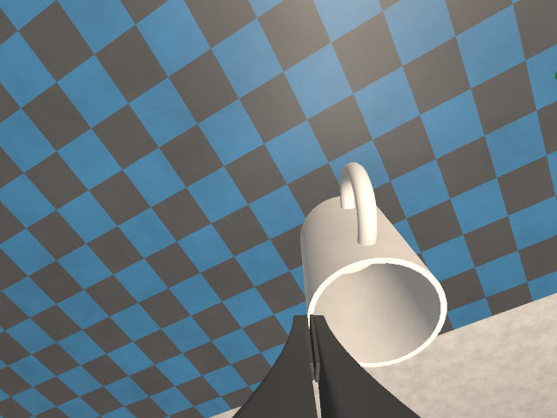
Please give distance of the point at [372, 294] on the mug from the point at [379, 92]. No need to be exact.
I get 14 cm.
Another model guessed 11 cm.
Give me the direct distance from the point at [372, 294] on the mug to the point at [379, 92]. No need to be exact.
I'd say 14 cm.
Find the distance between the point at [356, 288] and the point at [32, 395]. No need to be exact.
I'd say 37 cm.
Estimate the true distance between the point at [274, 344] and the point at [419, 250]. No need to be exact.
roughly 16 cm
